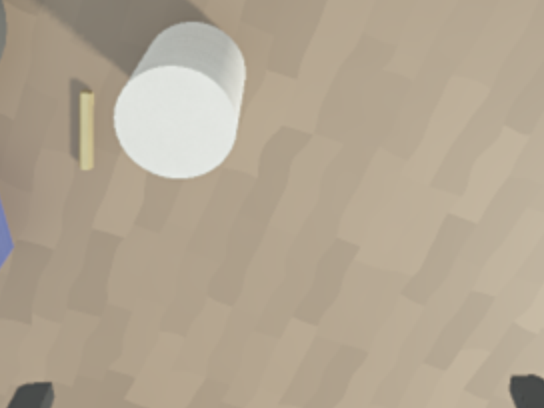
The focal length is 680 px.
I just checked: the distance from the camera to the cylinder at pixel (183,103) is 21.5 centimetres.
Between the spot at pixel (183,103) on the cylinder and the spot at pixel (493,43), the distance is 12.5 centimetres.
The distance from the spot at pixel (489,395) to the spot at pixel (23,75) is 26.7 centimetres.
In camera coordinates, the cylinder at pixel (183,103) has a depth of 21.5 centimetres.
